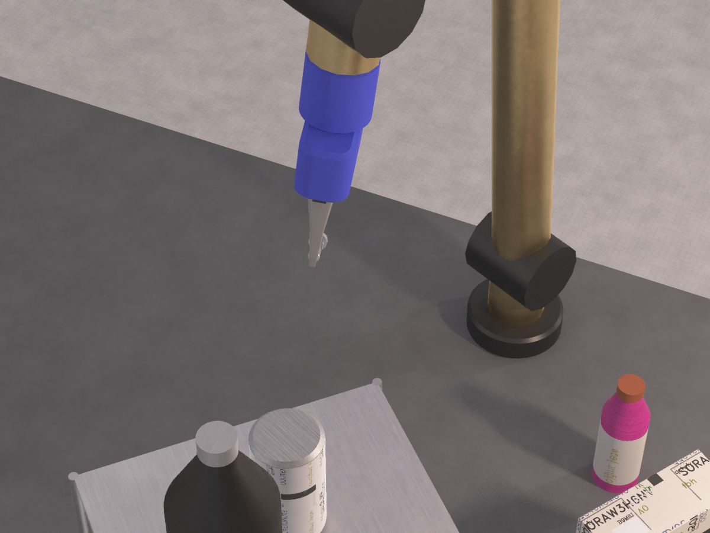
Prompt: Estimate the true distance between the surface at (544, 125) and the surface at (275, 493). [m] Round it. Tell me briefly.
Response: Roughly 0.7m.

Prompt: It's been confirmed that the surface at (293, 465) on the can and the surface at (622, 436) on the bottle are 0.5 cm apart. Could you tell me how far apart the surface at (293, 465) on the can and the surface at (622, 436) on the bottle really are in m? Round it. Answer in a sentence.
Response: It looks closer to 0.5m, so I'd double-check that 0.5 cm.

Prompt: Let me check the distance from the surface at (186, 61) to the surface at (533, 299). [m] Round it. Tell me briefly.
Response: Roughly 1.9m.

